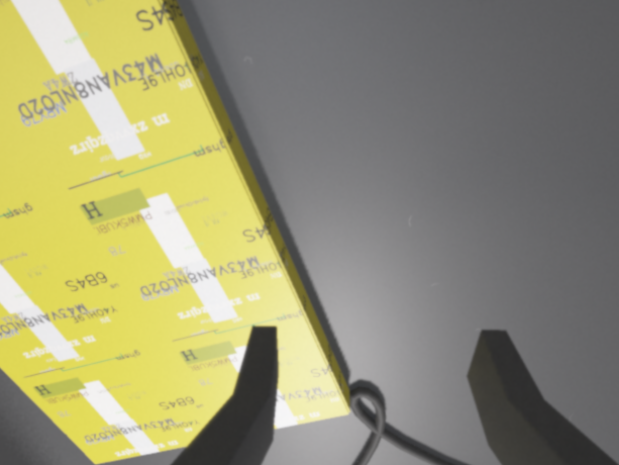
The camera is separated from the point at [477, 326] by 9.1 inches.
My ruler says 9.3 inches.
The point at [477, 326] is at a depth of 9.3 inches.
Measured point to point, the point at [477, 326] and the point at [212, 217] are 5.6 inches apart.
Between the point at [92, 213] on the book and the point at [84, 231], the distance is 0.4 inches.
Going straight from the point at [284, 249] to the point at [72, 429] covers 6.6 inches.
